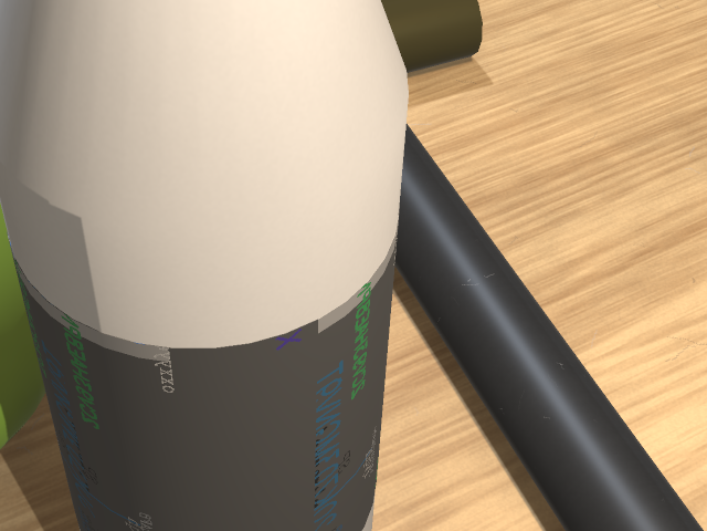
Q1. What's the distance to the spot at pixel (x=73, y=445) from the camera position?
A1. The camera is 203mm from the spot at pixel (x=73, y=445).

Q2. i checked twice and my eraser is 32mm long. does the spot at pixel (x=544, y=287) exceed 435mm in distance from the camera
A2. Nope

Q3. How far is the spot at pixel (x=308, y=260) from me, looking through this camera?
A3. It's about 164mm away.

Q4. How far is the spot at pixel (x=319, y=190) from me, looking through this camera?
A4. Somewhere near 157mm.

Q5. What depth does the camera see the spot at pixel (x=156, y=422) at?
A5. Roughly 183mm from the viewpoint.

